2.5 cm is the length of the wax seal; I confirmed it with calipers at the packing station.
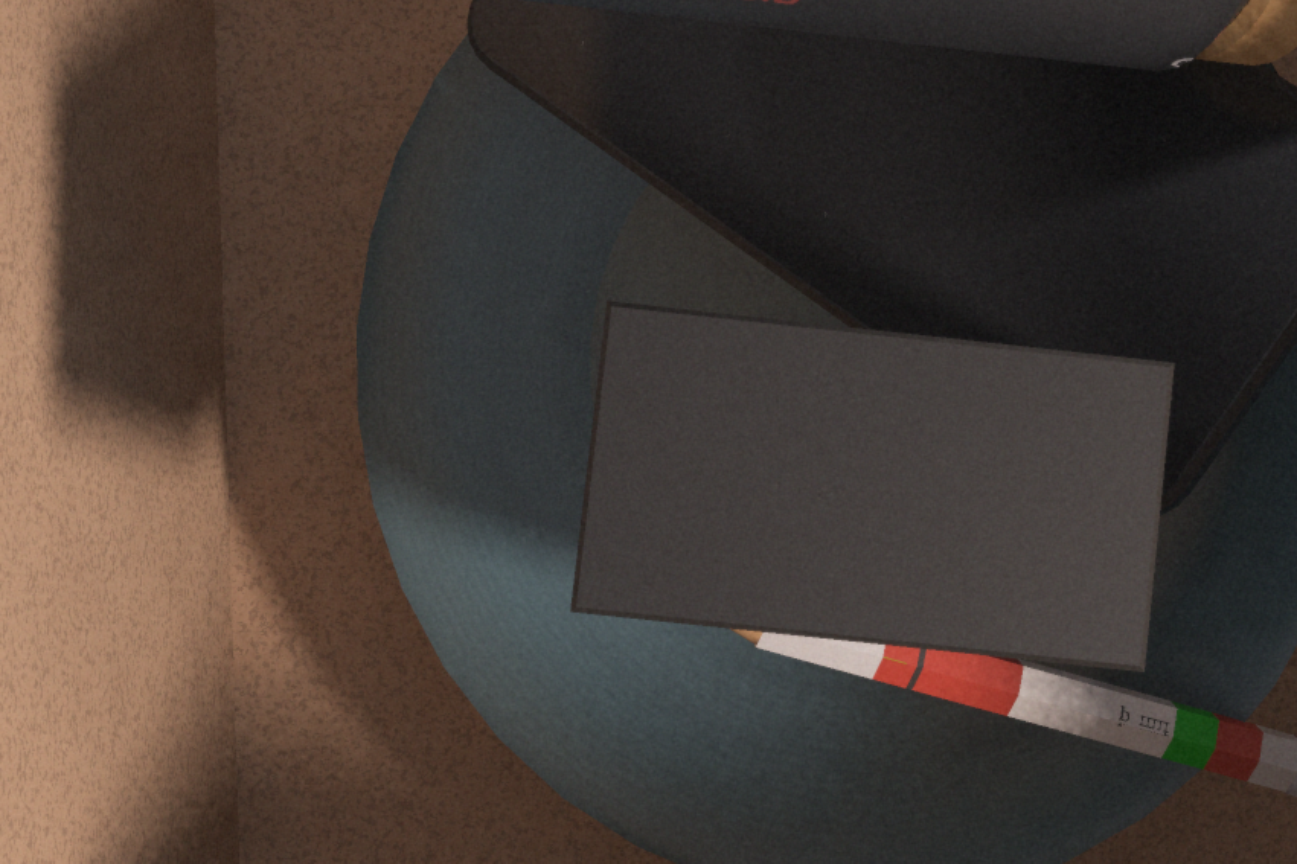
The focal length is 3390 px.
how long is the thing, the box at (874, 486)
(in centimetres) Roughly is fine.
8 cm.
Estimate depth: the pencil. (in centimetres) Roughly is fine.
58 cm.
